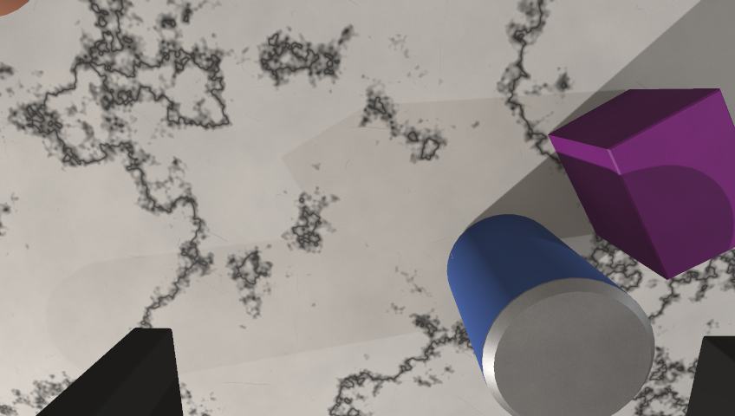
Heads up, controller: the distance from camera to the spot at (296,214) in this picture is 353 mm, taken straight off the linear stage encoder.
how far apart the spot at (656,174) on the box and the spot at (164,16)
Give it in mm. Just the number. 334
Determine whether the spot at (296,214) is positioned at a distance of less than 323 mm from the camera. no
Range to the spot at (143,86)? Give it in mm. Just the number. 331
